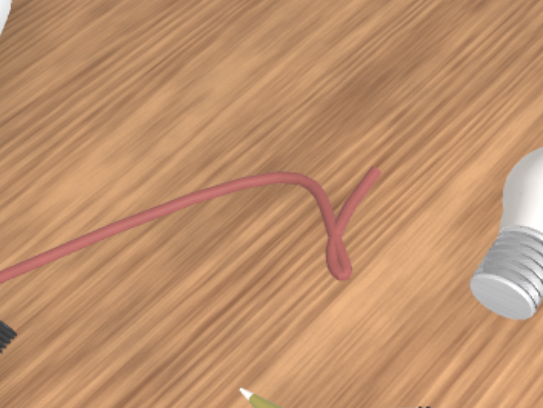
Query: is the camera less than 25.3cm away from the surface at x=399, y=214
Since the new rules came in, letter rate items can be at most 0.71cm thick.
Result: No.
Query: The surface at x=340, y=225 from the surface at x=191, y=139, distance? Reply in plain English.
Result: Just about 10.8cm.
